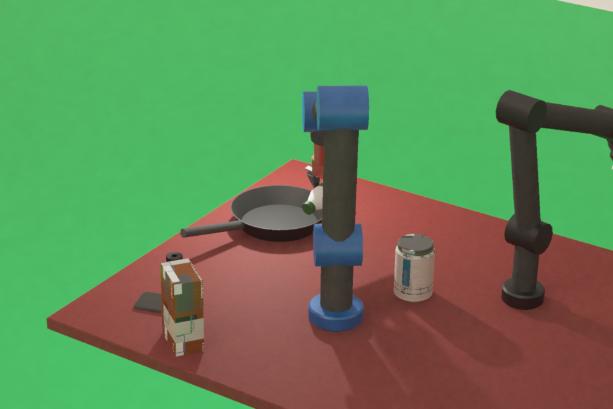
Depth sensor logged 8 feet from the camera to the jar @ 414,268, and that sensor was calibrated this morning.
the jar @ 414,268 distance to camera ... 8 feet
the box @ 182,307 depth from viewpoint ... 7 feet
